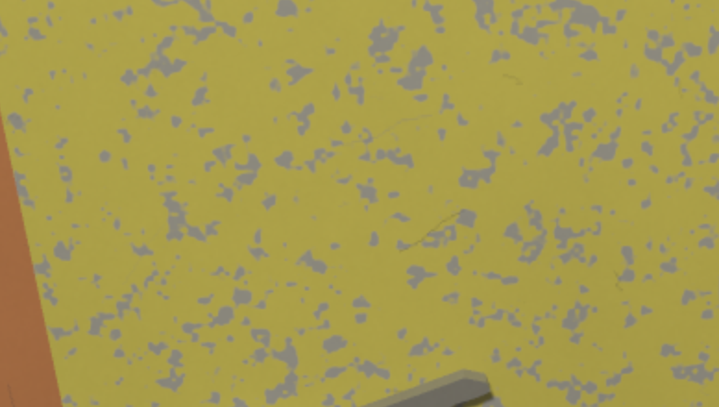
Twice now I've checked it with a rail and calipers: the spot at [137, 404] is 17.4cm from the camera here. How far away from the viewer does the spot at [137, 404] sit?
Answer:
You said it's 17.4cm.
